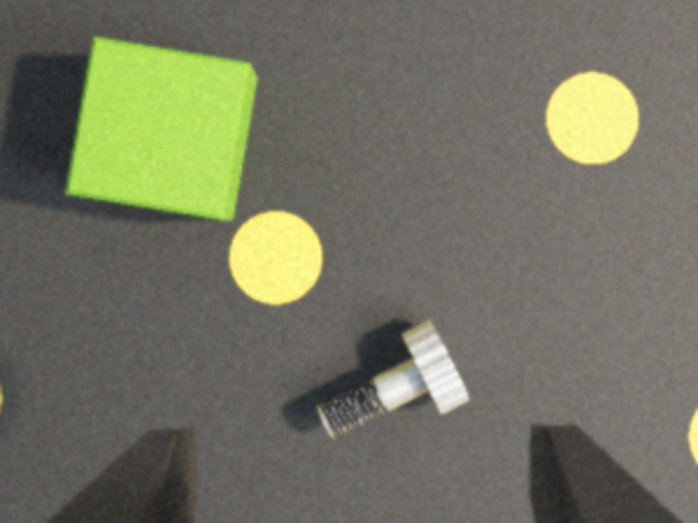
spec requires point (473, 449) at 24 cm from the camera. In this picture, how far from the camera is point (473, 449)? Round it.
25 cm

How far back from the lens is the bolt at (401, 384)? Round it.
24 cm

